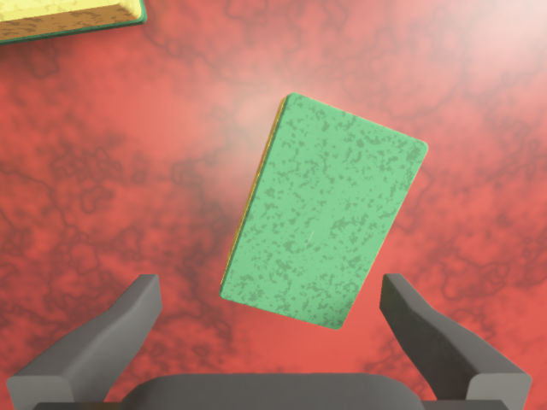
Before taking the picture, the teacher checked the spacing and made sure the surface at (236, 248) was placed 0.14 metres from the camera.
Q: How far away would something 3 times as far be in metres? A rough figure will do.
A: 0.42
